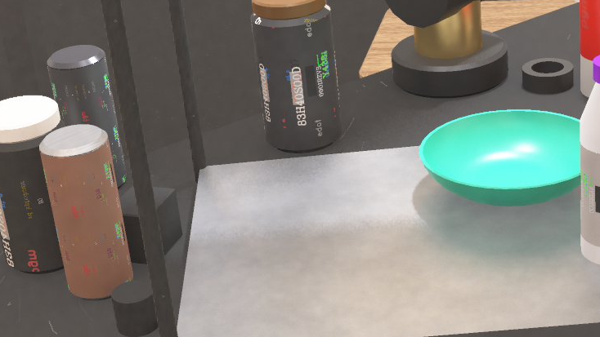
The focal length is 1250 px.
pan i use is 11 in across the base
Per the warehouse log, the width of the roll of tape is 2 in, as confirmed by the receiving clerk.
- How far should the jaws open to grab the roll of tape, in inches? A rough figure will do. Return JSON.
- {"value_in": 2}
